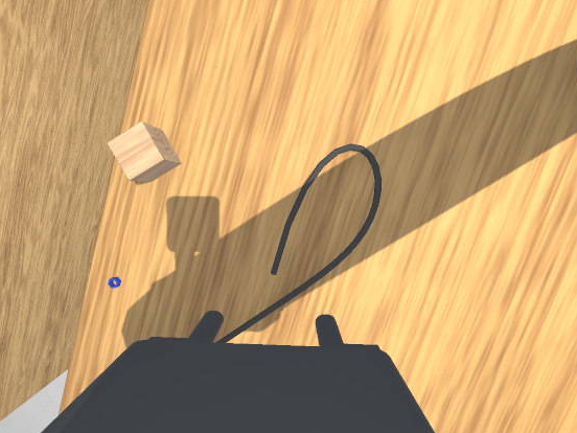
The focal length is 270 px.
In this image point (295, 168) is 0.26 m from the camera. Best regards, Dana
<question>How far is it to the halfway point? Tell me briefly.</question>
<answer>That would be 0.13 m.</answer>
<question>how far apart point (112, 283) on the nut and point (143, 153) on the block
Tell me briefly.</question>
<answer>It comes to 0.147 m.</answer>
